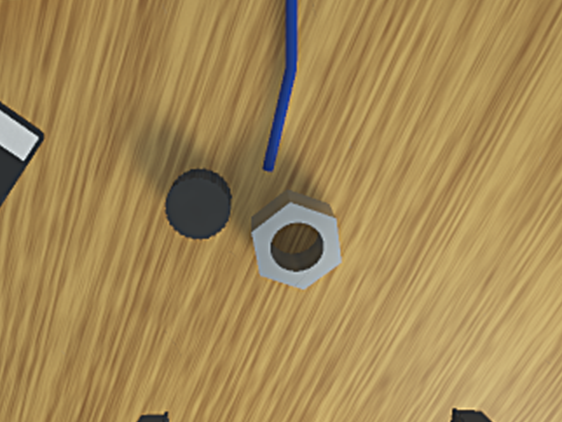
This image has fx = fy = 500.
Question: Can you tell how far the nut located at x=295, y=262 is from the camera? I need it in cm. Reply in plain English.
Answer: The z-distance from the camera to the nut located at x=295, y=262 is 24.2 cm.

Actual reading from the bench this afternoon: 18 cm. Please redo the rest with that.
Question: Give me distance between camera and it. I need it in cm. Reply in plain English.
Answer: The camera is separated from the nut located at x=295, y=262 by 18 cm.

